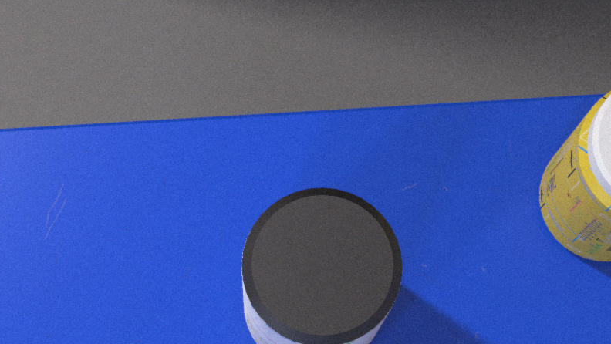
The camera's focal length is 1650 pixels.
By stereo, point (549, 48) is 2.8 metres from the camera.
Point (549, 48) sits 2.8 metres from the camera.
